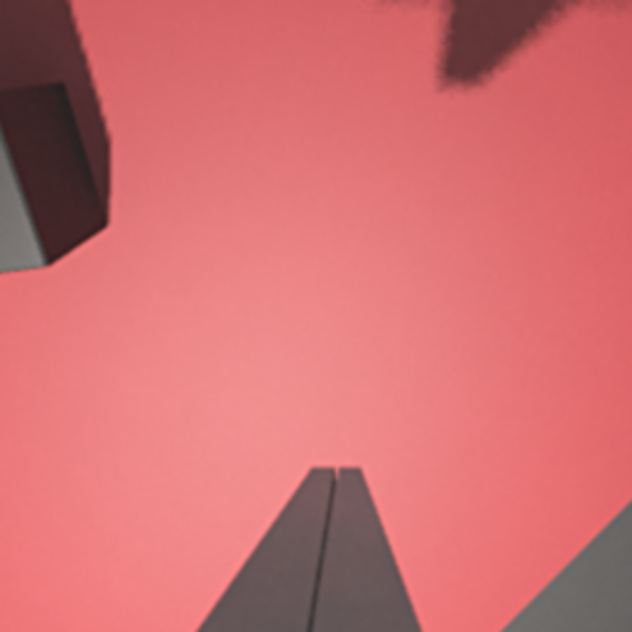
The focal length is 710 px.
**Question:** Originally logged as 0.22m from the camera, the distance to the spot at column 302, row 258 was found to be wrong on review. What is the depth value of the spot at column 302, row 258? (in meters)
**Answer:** The range from the camera to the spot at column 302, row 258 is 0.242 meters.

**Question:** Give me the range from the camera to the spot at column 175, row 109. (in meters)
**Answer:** Measured from the camera, the spot at column 175, row 109 is 0.228 meters away.

